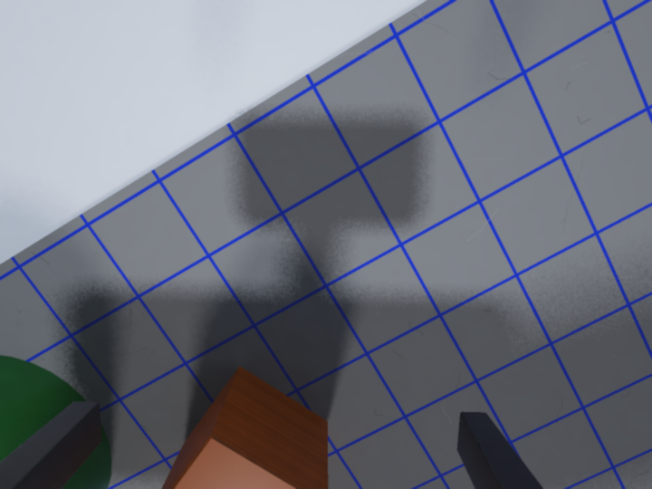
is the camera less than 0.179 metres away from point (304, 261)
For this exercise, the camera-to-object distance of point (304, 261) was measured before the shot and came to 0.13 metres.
Yes
